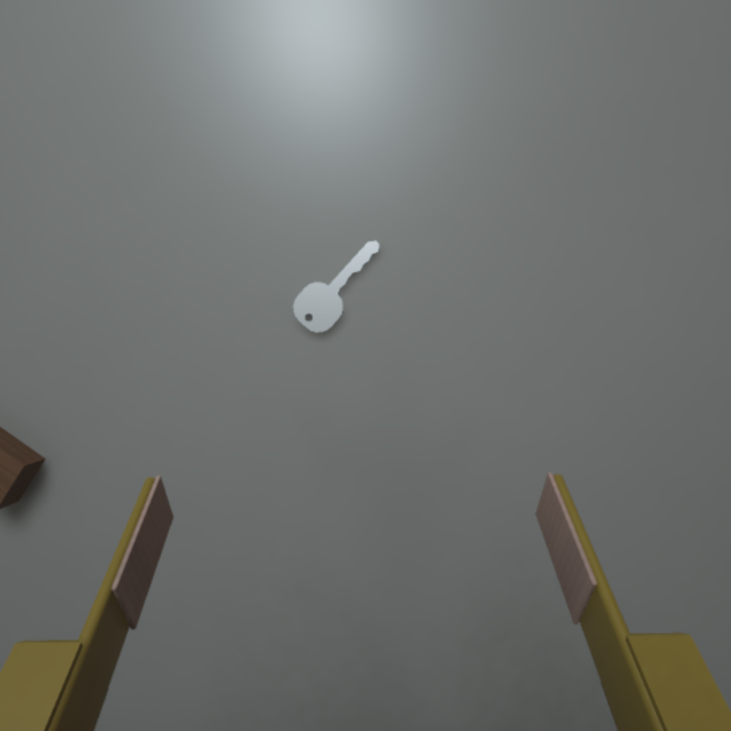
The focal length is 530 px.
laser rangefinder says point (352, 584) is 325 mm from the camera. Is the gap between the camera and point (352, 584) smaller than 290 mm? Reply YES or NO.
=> NO
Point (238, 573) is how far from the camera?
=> 329 mm
